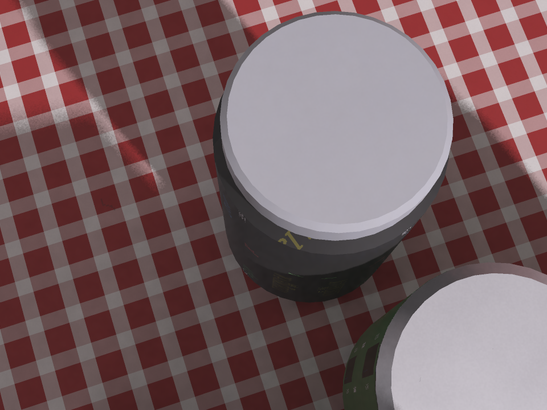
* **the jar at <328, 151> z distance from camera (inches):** 9.7
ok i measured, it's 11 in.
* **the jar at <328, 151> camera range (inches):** 11
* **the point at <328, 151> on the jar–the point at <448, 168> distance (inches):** 7.1
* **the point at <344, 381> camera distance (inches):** 16
